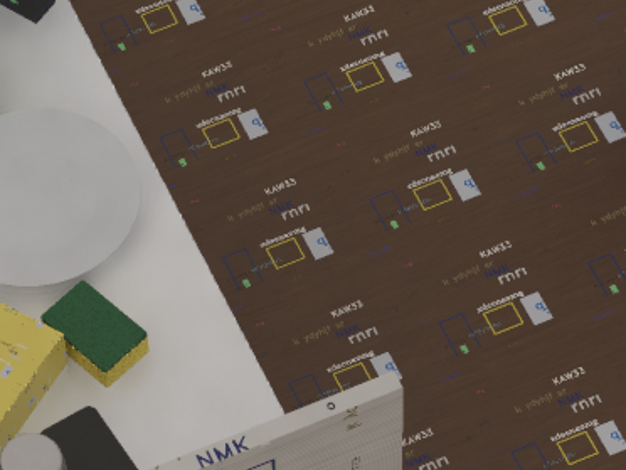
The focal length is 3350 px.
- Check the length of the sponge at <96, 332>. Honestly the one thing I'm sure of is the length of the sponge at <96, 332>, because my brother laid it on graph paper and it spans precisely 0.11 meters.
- 0.11 meters
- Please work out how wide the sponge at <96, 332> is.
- Around 0.08 meters
